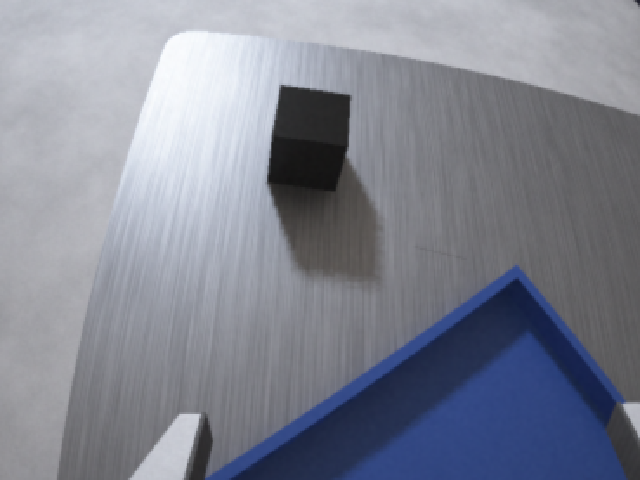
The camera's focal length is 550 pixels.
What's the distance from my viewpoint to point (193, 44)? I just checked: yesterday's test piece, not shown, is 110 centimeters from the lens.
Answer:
Close to 29.8 centimeters.
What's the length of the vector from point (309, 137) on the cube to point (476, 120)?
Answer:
I'd say 11.8 centimeters.
